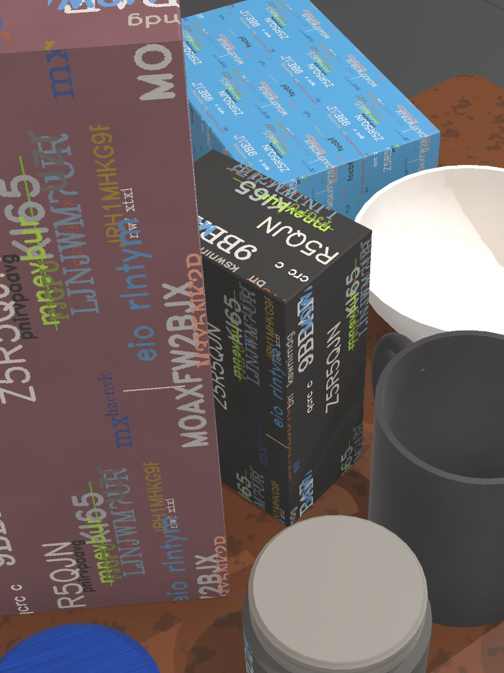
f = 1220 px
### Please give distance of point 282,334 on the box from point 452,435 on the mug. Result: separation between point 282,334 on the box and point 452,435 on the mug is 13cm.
13cm

